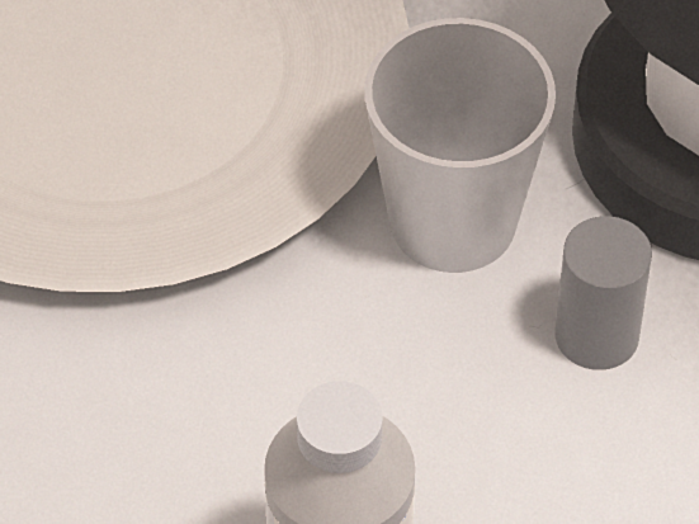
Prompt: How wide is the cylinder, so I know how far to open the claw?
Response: The cylinder measures 3.4 centimetres across.

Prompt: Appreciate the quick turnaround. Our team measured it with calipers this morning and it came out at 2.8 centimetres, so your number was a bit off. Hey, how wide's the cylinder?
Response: The width of the cylinder is 2.8 centimetres.

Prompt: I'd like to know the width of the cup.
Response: For the cup, the width is 5.8 centimetres.

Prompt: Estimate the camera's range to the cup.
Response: In camera coordinates, the cup has a depth of 97.7 centimetres.

